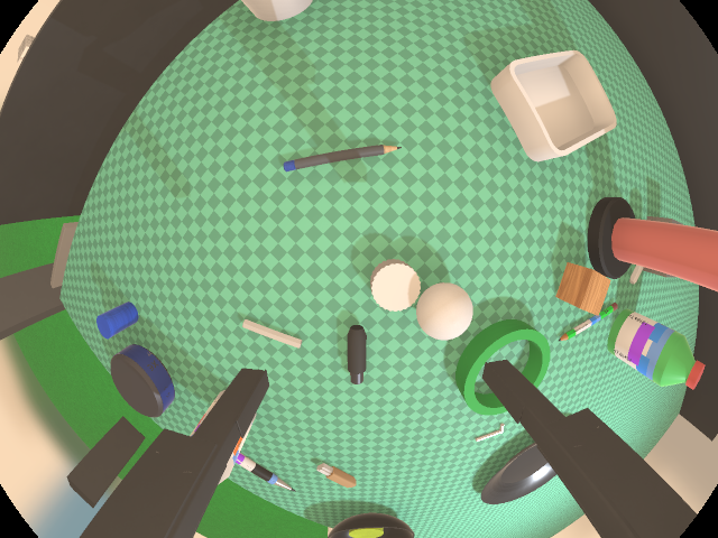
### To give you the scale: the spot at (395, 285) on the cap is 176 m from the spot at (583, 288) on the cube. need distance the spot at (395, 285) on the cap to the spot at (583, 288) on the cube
Roughly 176 mm. The 176 m figure must have the wrong number or unit.

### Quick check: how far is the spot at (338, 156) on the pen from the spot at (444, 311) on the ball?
130 mm

